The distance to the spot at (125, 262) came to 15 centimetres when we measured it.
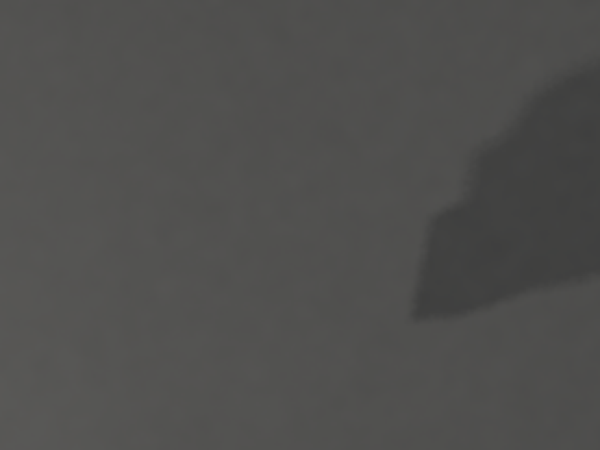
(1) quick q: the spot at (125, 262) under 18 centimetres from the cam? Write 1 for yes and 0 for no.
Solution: 1
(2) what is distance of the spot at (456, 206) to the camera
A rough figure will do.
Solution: The depth is 16 centimetres.
